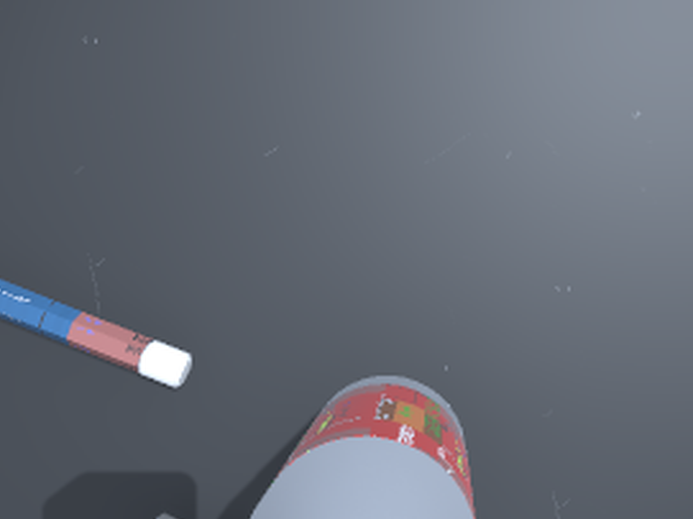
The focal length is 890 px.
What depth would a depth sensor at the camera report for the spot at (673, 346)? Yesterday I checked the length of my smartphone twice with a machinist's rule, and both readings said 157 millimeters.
roughly 246 millimeters
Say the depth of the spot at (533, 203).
roughly 249 millimeters
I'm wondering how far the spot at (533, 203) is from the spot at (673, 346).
roughly 58 millimeters
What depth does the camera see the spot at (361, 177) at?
roughly 254 millimeters
